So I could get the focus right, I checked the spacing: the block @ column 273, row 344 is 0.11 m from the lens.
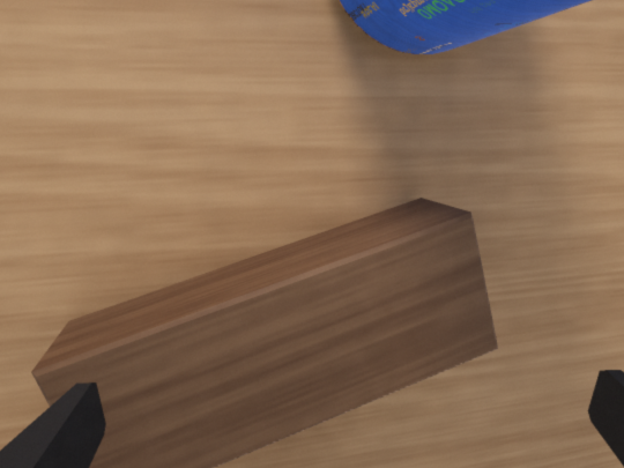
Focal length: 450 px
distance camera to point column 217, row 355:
0.11 m.
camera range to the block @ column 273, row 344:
0.11 m.
